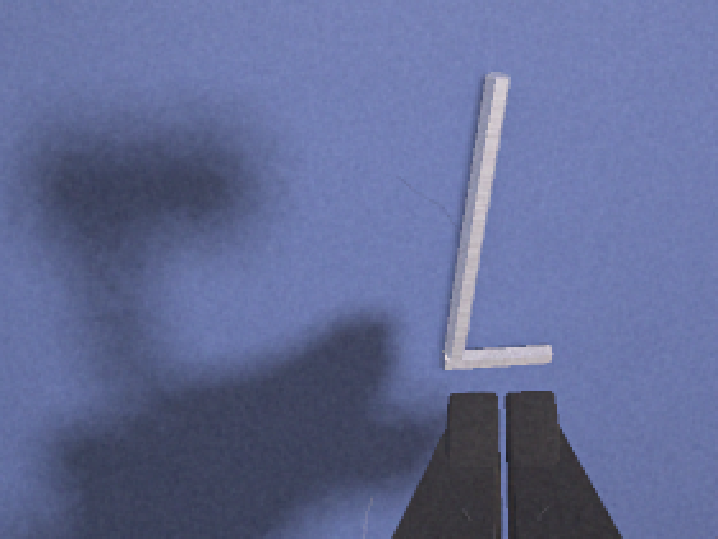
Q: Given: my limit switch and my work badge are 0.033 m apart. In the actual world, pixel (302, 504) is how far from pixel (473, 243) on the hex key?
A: 0.106 m.
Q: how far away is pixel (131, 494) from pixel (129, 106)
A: 0.123 m.
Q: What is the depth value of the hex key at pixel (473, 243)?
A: 0.188 m.
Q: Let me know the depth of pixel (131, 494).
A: 0.226 m.
